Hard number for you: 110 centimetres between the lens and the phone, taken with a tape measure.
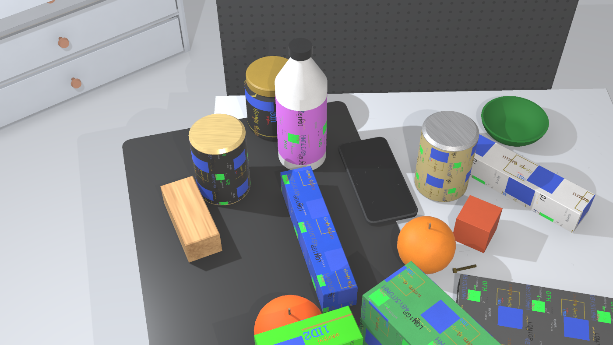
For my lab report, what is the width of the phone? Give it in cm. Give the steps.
Distance = 110.0 cm (as stated)
Endpoints: (353, 190), (400, 171)
Size in pixels = sqrt((400 - 353)^2 + (190 - 171)^2) = 51 px
Focal length ≈ 760 px
Real size = distance * size in pixels / focal length = 110.0 * 51 / 760 = 7.4 cm
